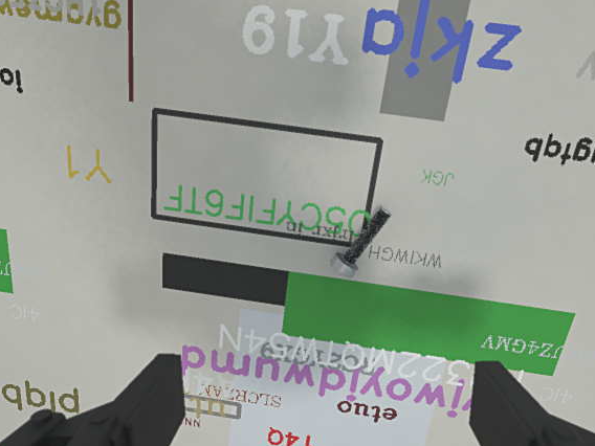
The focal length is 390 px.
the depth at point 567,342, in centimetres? 22.1 cm.
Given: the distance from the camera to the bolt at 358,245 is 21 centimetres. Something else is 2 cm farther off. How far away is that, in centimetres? 23 cm.
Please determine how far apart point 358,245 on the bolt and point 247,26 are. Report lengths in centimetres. 12.5 cm.
